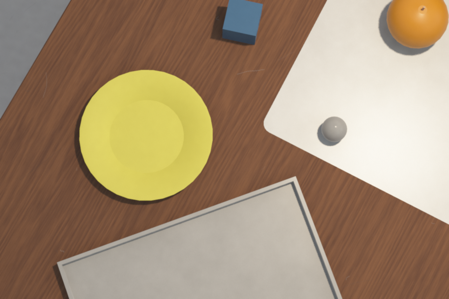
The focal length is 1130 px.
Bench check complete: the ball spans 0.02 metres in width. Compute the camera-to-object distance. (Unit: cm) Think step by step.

Physical size ~ 2.0 cm (as stated)
Endpoints: (325, 138), (343, 120)
Apparent size = sqrt((343 - 325)**2 + (138 - 120)**2) = 25 px
Distance = focal length * physical size / apparent size = 1130 * 2.0 / 25 = 90.4 cm
